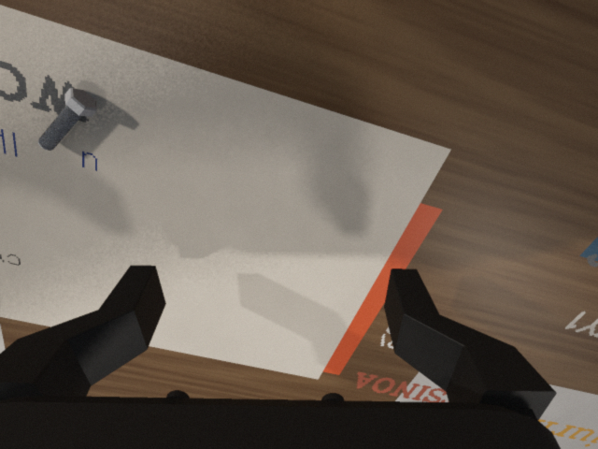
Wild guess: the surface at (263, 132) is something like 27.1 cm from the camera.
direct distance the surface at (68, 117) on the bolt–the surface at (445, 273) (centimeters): 14.7
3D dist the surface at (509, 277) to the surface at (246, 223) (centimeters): 11.1
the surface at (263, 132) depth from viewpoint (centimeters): 12.4
